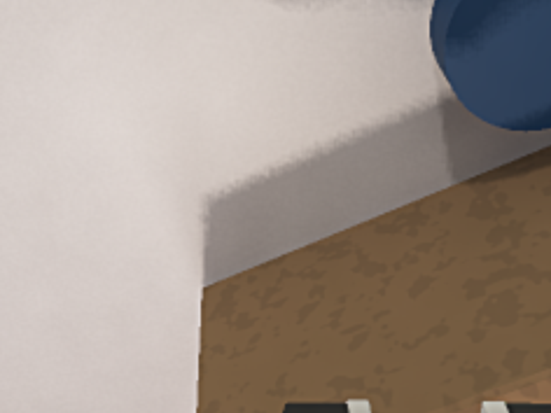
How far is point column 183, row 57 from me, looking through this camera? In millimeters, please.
149
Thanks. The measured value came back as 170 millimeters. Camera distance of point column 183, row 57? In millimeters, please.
170
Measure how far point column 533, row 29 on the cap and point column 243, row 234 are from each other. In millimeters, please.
70
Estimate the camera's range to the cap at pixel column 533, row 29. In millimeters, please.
157
